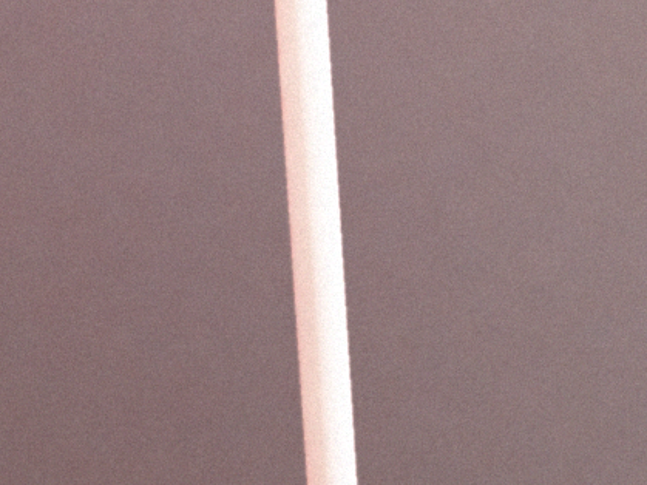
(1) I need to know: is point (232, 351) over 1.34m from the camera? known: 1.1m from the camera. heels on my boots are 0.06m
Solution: no
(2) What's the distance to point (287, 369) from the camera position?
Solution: approx. 1.1m
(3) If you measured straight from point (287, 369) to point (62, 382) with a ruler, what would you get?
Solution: approx. 0.05m
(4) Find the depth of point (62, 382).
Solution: approx. 1.12m
